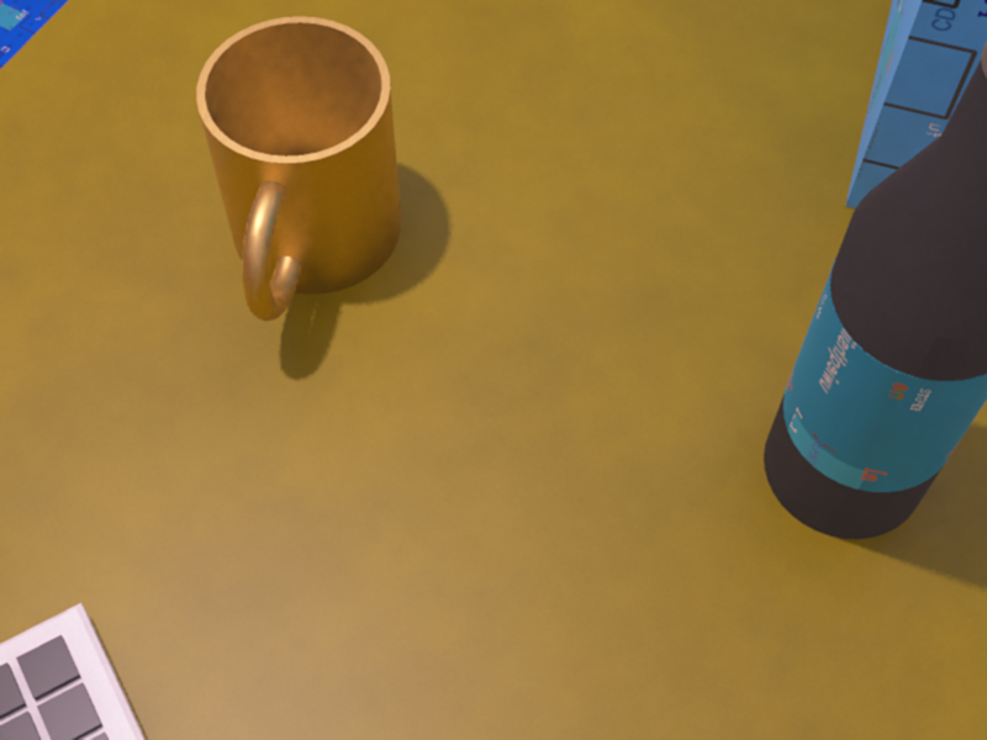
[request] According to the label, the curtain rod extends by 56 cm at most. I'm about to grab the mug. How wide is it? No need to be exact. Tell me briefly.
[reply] The mug has a width of 7 cm.
